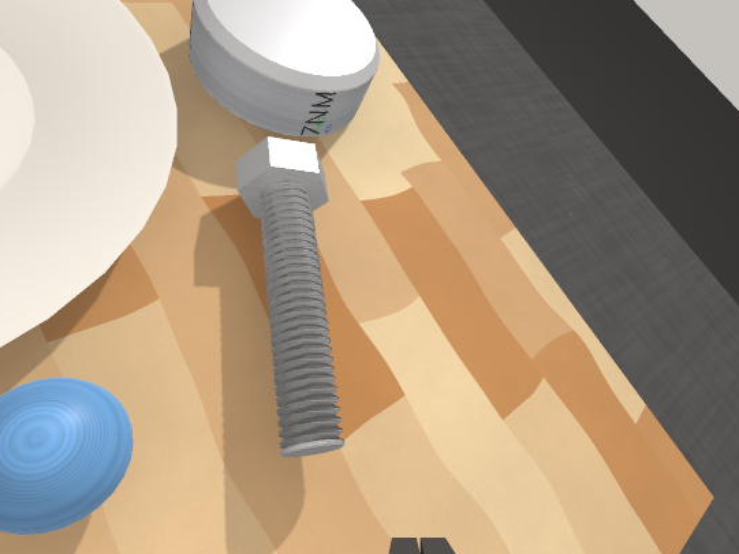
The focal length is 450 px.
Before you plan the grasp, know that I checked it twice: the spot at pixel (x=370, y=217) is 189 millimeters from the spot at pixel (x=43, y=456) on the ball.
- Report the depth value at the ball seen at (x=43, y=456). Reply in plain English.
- The depth is 118 millimeters.
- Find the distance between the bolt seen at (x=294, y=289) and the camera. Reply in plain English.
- The depth is 187 millimeters.
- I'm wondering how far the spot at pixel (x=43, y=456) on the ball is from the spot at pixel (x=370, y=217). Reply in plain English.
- Straight line: 189 millimeters.
